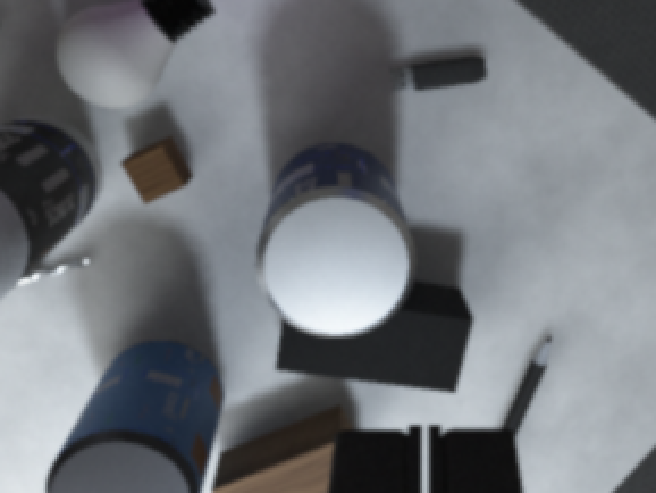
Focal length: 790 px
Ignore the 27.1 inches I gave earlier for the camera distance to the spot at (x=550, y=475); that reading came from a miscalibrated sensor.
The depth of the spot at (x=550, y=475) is 20.8 inches.
